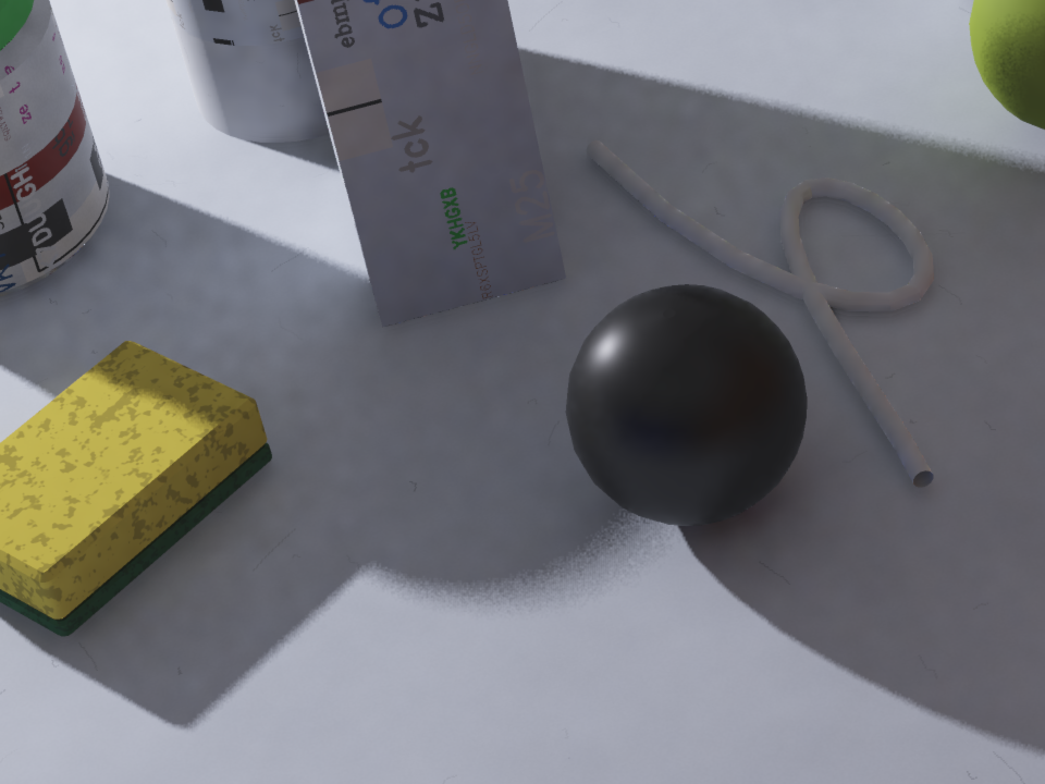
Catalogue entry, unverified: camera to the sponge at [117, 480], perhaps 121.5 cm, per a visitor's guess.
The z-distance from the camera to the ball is 85.8 cm.
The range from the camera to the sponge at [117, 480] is 92.2 cm.
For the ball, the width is 6.5 cm.
